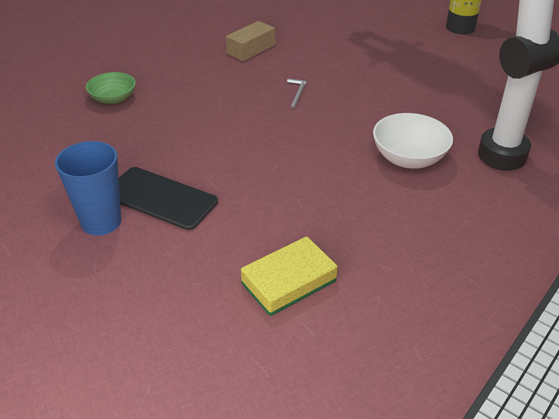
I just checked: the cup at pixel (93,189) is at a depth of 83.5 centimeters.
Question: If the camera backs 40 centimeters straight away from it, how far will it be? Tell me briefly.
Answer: Going by the figure you gave, it's 123.5 centimeters.

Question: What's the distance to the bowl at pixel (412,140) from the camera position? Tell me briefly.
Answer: 105.1 centimeters.

